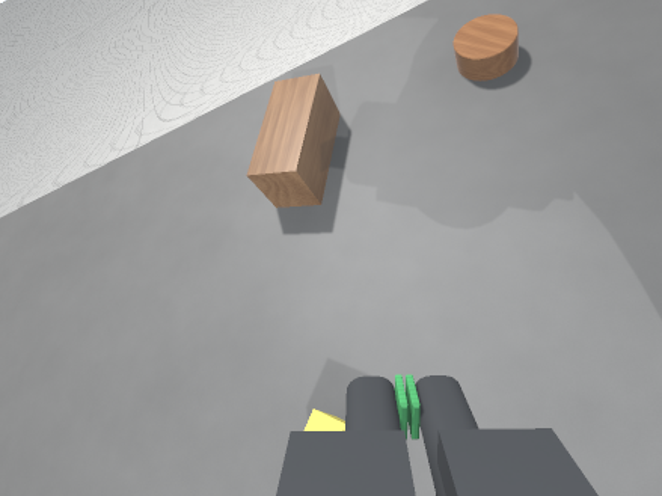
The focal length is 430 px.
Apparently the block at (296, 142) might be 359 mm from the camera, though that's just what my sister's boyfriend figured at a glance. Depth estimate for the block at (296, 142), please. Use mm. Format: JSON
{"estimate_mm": 299}

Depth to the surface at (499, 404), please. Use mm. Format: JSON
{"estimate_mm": 215}

